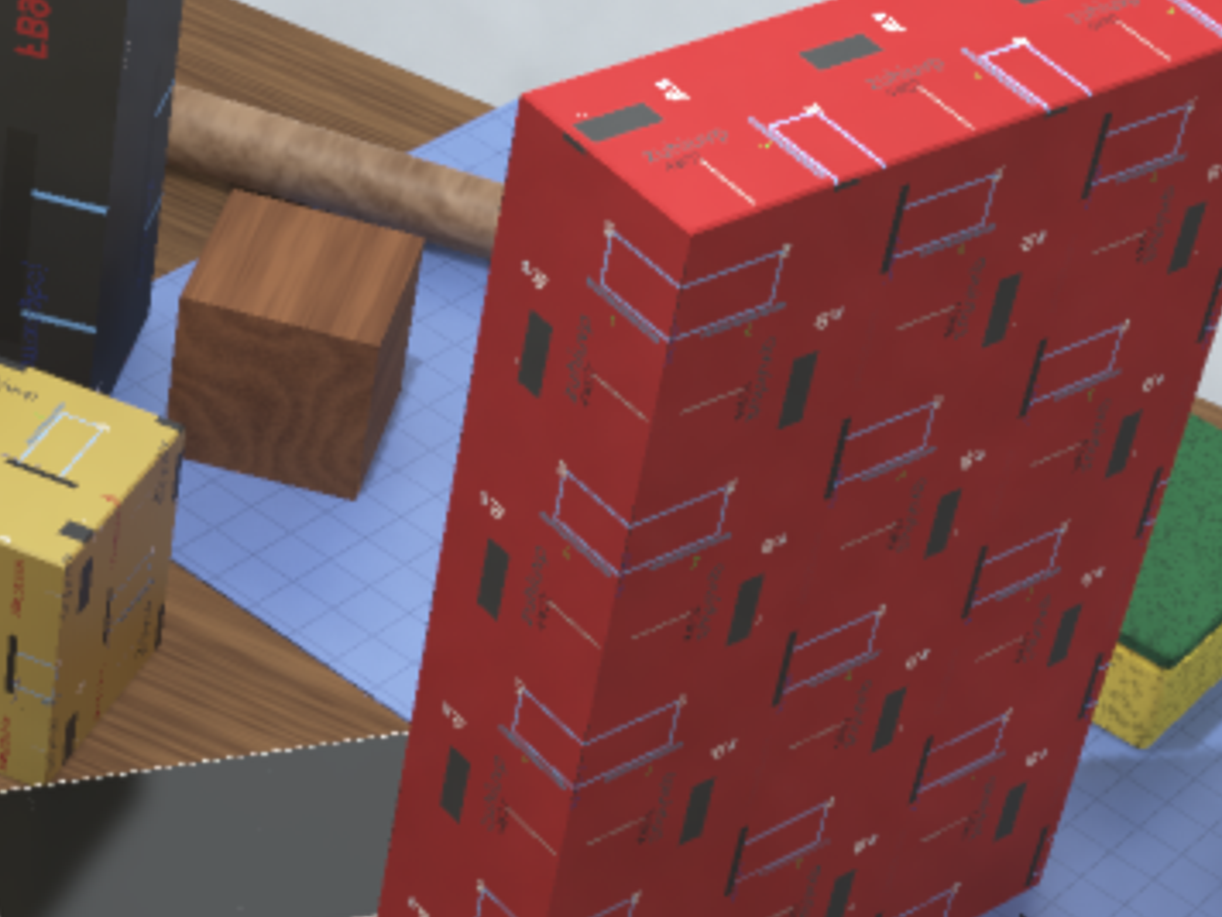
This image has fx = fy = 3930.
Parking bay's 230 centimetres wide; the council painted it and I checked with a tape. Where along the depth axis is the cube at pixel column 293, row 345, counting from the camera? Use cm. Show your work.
Physical size ≈ 6.5 cm
Opposite edges: (178, 316), (402, 372)
Size in pixels = √((402 − 178)² + (372 − 316)²) = 231 px
Distance = focal length × physical size ÷ size in pixels = 3930 × 6.5 ÷ 231 = 110.6 cm
